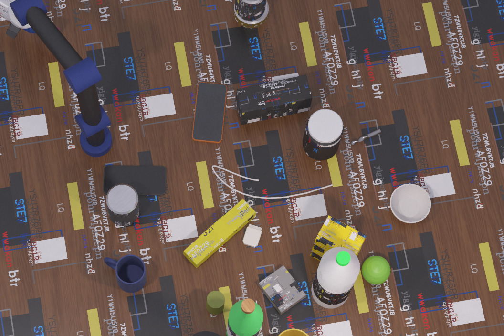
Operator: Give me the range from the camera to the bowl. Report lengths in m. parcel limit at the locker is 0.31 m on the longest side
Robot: 3.72
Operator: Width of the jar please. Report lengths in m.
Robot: 0.08
